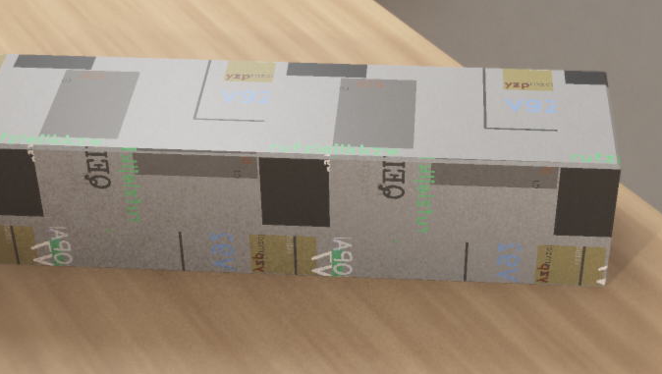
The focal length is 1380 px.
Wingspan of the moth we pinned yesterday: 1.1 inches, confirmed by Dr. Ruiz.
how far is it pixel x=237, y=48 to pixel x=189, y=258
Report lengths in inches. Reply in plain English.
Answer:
It comes to 4.1 inches.
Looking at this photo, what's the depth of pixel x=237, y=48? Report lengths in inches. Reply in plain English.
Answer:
About 16.4 inches.
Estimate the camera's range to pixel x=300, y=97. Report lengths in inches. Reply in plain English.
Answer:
Roughly 13 inches from the viewpoint.
